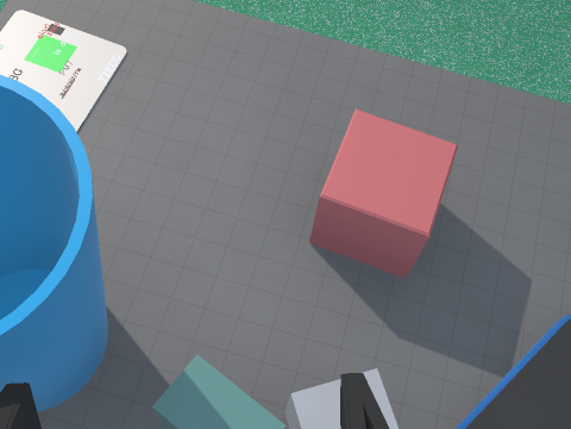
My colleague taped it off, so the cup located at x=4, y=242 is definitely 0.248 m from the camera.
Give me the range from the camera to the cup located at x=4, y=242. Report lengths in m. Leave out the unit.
0.248
